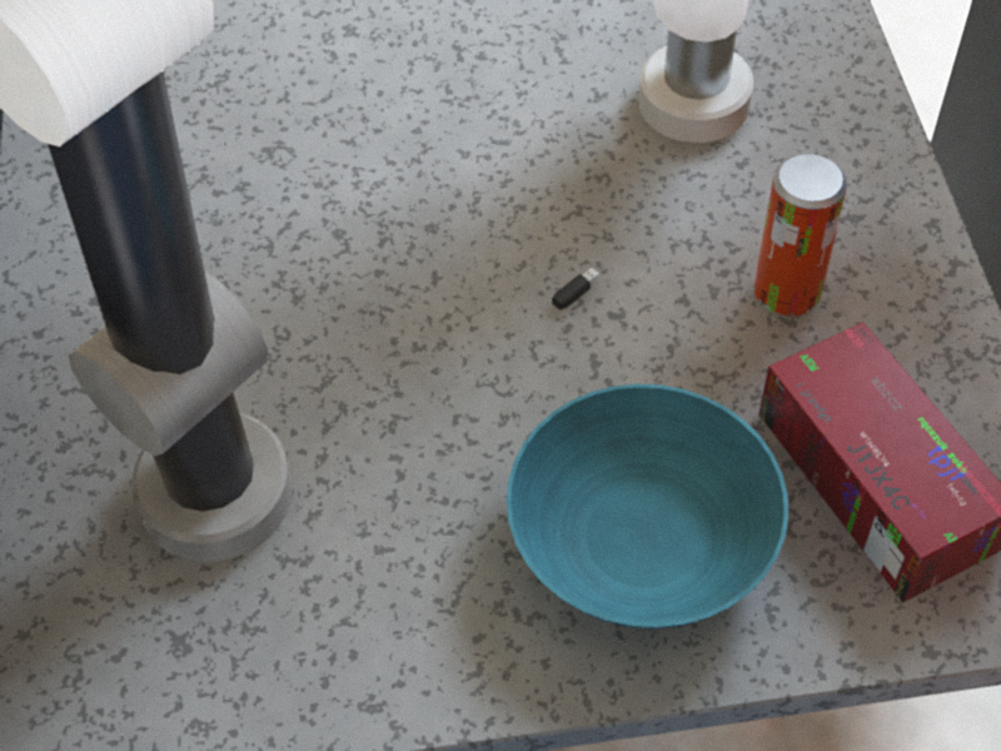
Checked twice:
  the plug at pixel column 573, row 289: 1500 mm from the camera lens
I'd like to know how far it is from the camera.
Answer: 1500 mm.
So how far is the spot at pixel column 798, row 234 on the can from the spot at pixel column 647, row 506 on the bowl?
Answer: Roughly 284 mm.
